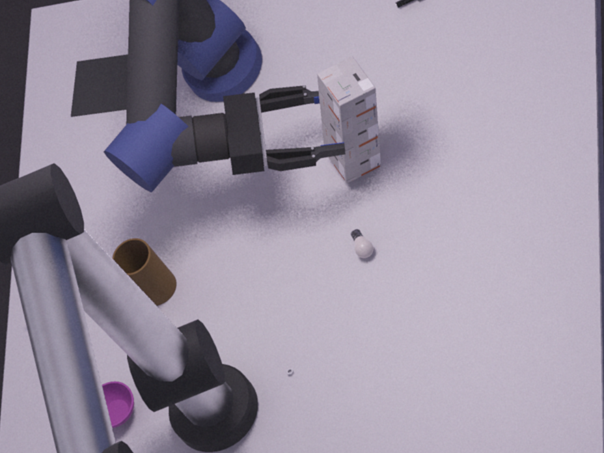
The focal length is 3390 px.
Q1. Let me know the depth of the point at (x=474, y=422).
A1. 513 centimetres

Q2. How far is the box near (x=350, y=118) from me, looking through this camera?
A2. 526 centimetres

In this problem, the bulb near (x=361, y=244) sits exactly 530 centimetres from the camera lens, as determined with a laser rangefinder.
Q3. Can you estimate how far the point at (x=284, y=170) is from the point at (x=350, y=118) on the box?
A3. 14 centimetres

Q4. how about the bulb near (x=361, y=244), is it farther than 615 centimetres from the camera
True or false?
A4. False

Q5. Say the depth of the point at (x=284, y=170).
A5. 528 centimetres

